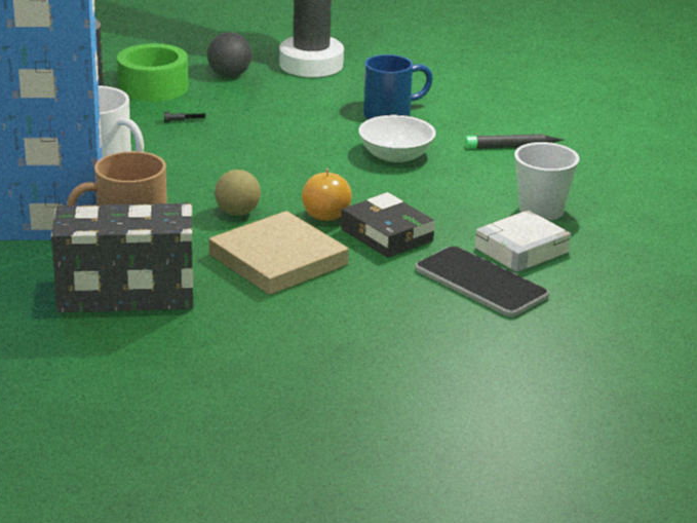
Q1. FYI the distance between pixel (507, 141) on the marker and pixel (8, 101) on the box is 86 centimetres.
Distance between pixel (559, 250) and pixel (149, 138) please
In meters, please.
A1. 0.75

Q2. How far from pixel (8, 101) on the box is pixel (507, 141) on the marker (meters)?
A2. 0.86

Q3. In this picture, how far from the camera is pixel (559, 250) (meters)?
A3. 2.3

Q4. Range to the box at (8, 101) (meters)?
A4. 2.19

